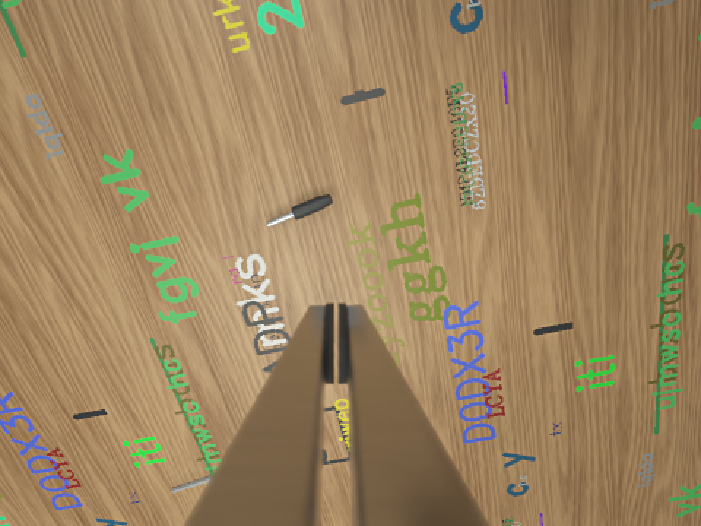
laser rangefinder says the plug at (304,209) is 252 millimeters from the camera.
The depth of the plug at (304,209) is 252 millimeters.
